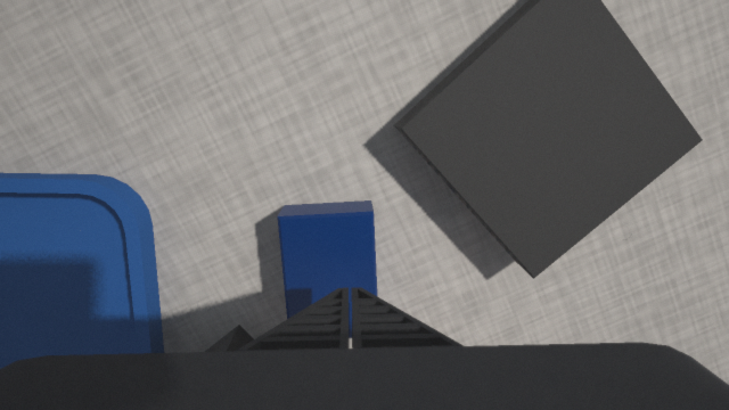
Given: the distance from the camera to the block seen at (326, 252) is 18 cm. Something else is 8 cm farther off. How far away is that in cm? 26 cm
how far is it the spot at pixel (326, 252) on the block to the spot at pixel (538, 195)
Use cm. 8.8 cm
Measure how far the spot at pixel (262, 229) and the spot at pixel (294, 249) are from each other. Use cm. 2.8 cm
